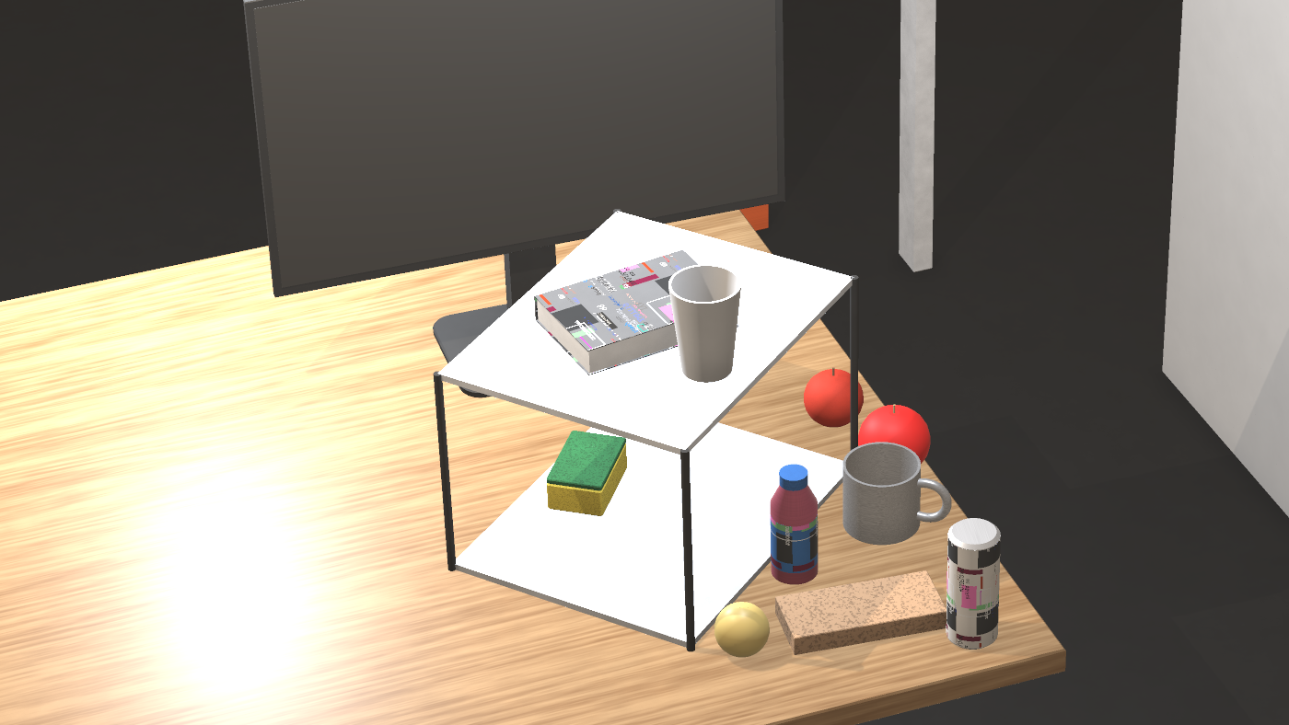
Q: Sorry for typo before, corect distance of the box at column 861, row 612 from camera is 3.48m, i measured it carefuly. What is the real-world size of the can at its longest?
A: about 0.13m
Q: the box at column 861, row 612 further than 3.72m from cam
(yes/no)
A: no
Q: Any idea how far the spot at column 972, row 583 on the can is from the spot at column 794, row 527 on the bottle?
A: about 0.19m
